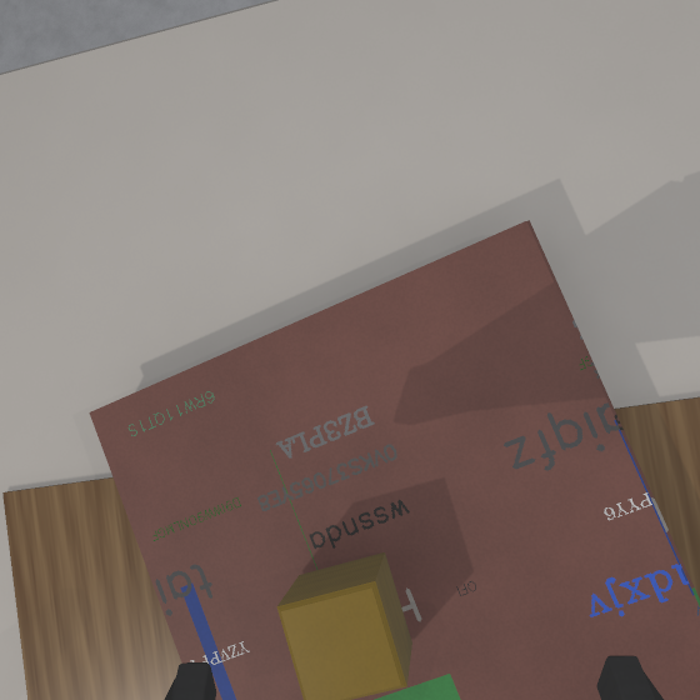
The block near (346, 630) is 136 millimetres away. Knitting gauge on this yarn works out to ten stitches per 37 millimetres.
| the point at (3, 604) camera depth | 192 millimetres. |
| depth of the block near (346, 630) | 136 millimetres. |
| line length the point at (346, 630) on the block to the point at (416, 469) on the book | 42 millimetres. |
